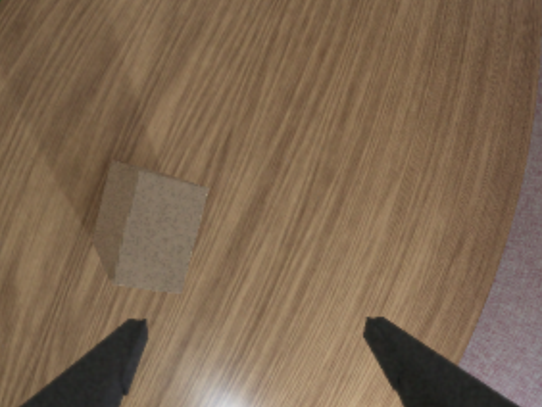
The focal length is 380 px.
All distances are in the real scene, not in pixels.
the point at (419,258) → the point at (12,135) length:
19.8 in.
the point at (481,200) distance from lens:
23.5 in.
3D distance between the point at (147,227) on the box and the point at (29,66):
6.1 in.
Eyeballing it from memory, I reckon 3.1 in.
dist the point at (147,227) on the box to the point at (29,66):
6.1 in.
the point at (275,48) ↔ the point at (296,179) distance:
4.9 in.
